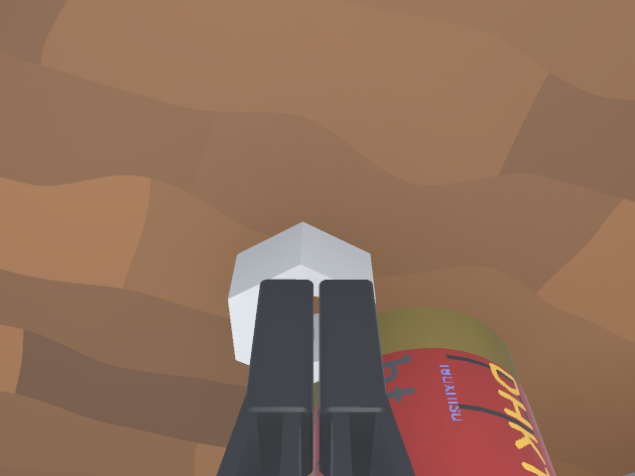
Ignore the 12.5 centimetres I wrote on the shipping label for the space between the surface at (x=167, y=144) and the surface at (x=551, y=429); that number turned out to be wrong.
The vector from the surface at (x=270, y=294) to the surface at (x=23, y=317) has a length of 8.1 centimetres.
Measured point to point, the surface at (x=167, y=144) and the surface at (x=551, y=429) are 13.9 centimetres apart.
